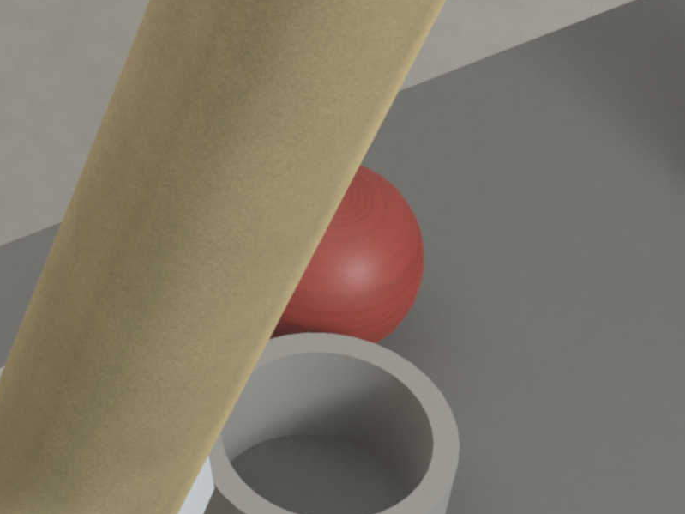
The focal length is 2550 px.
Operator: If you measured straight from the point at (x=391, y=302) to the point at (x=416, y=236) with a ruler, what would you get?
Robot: approximately 2.9 cm
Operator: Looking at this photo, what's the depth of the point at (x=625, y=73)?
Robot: approximately 112.7 cm
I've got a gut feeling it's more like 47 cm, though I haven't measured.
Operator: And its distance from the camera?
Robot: approximately 112.7 cm
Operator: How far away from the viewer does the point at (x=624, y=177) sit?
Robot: approximately 108.2 cm
